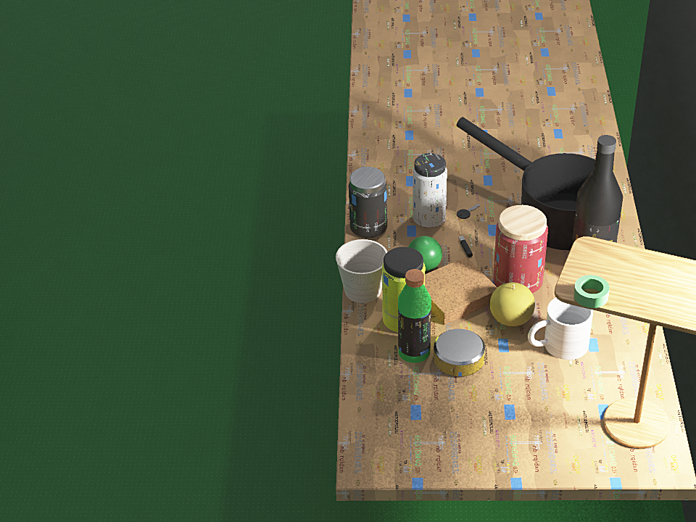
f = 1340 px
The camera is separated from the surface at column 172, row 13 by 4.71 meters.
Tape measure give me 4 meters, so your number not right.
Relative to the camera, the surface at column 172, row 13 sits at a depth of 4 meters.
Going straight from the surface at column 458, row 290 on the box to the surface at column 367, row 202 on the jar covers 0.2 meters.
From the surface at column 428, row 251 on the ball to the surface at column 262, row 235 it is 1.26 meters.
